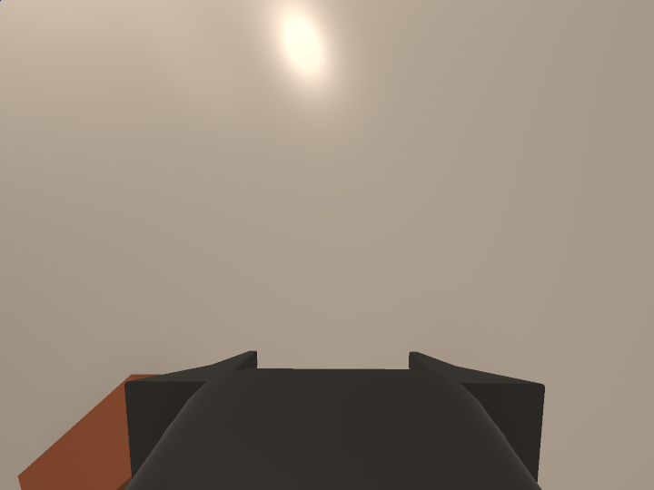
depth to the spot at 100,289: 8.6 in
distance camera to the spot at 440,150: 7.2 in
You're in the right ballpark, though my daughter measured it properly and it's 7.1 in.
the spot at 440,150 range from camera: 7.1 in
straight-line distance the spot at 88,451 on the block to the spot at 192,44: 10.1 in
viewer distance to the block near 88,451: 6.3 in
